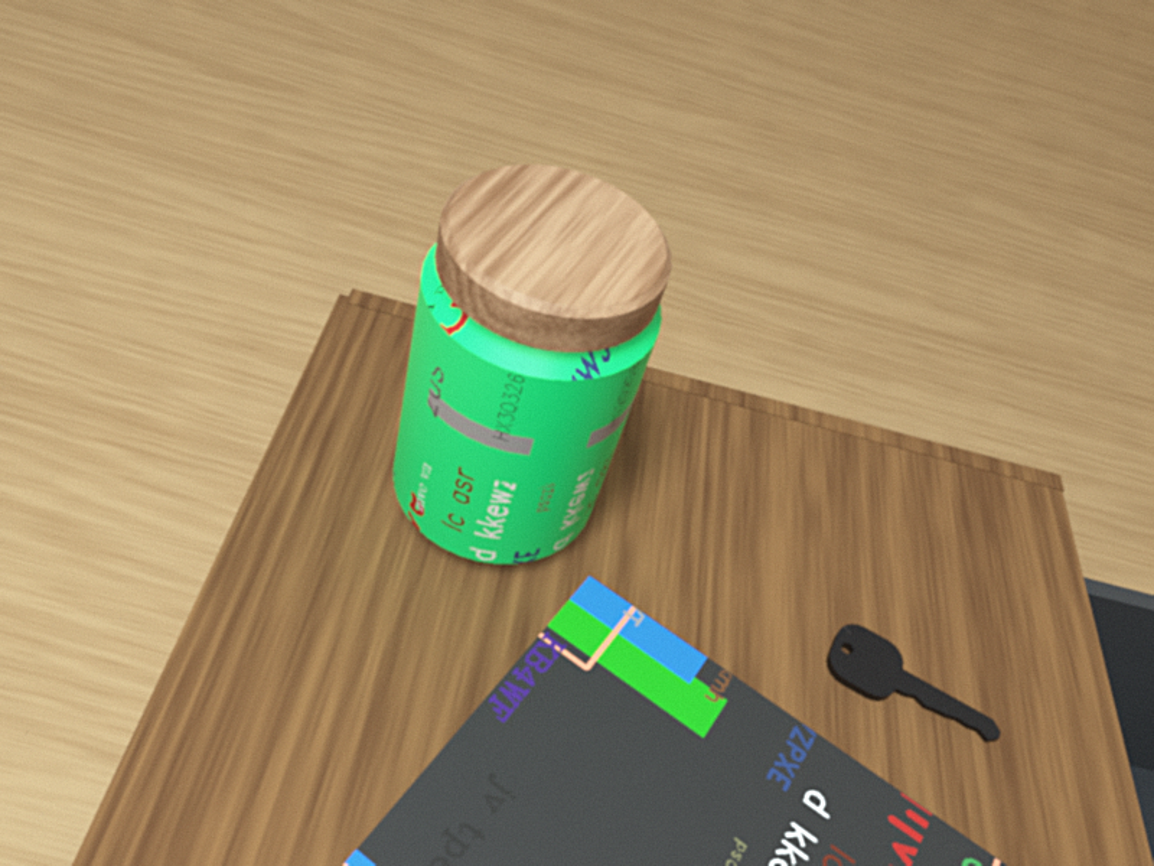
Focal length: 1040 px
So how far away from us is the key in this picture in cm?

The depth is 31.6 cm.

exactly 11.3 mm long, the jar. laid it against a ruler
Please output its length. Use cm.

It looks closer to 11.3 cm, so I'd double-check that 11.3 mm.

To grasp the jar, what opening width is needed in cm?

Maybe 6 cm.

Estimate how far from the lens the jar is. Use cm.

It's about 25.1 cm away.

